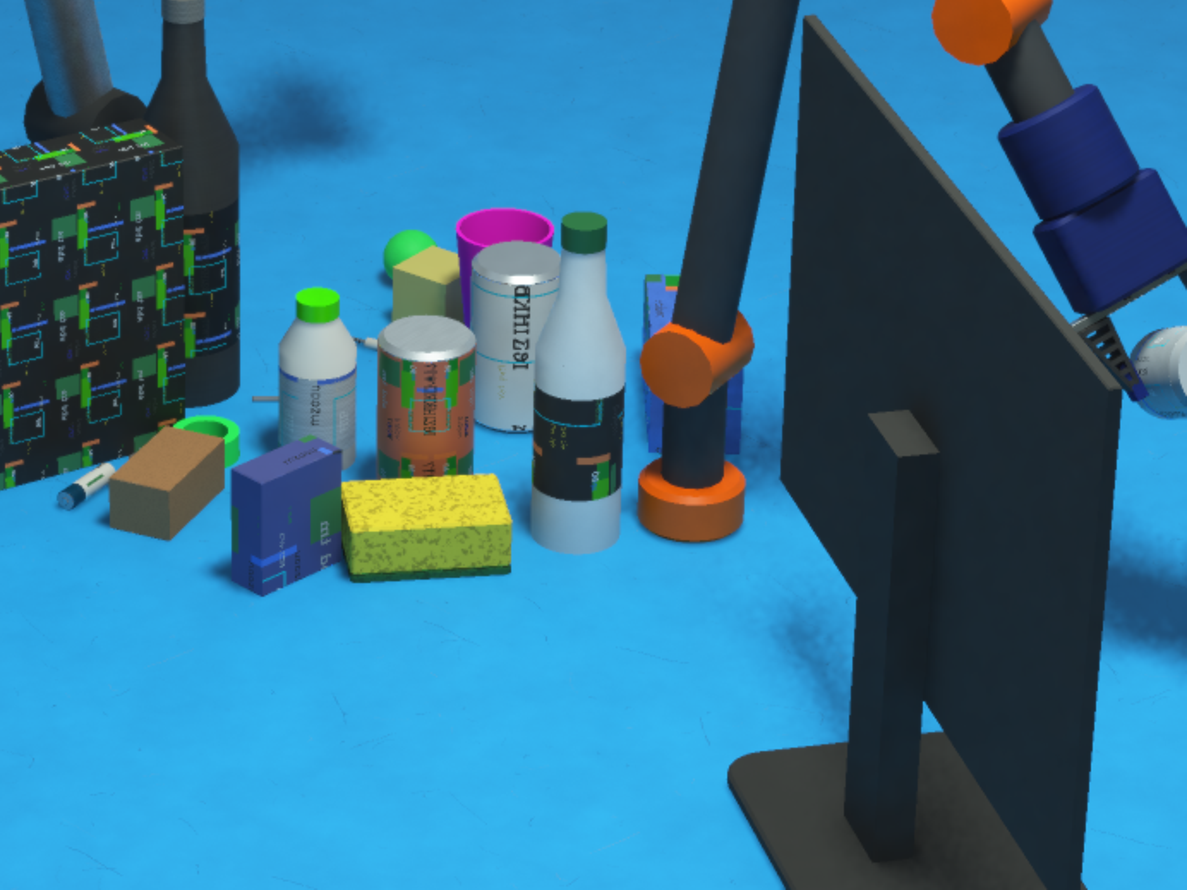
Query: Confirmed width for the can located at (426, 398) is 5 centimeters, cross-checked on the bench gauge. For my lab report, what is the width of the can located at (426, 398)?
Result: 5 centimeters
